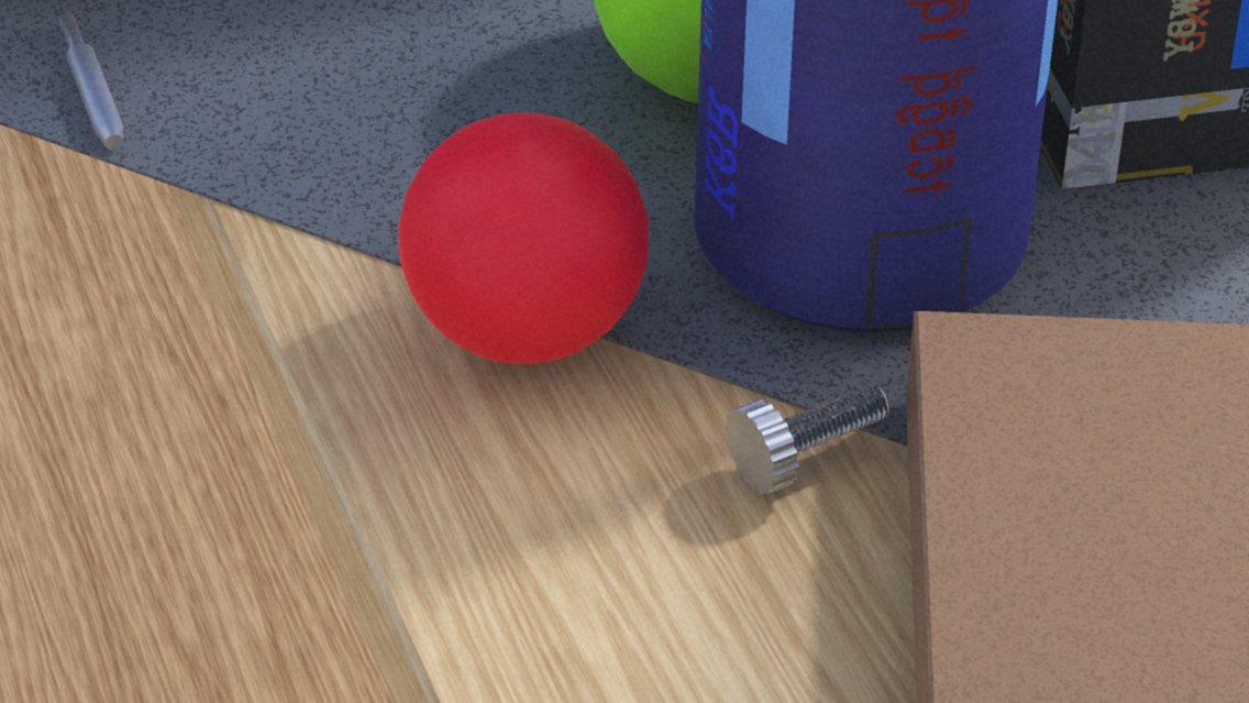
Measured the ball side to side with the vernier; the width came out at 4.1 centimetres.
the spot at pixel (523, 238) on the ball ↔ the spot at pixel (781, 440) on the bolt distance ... 5.2 centimetres
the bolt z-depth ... 47.5 centimetres
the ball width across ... 4.1 centimetres
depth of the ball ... 48.2 centimetres
